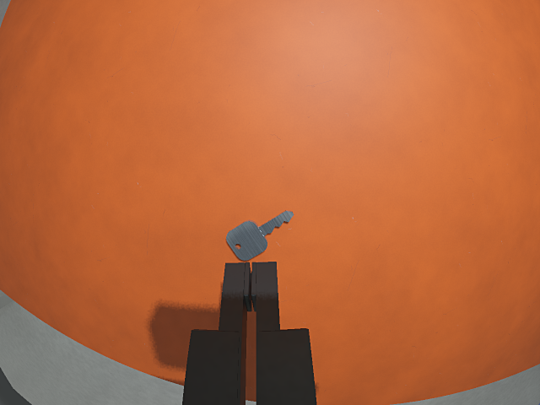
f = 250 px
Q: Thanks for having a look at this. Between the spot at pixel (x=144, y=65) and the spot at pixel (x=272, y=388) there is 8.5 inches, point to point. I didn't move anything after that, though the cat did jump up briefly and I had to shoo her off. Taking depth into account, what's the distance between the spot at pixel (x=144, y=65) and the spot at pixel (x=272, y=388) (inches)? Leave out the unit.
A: 8.5
